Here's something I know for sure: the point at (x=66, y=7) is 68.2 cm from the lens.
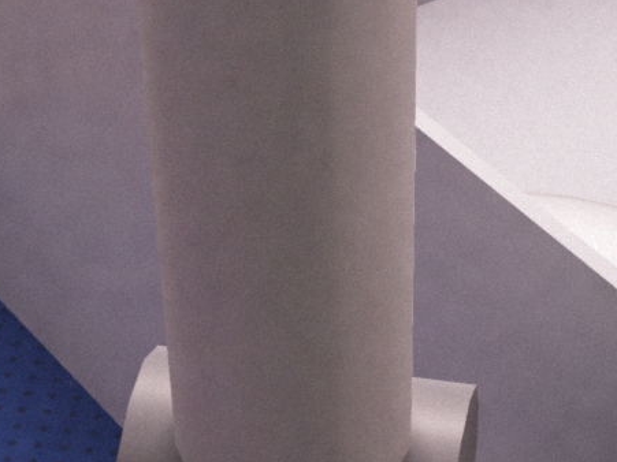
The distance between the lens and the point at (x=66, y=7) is 68.2 cm.
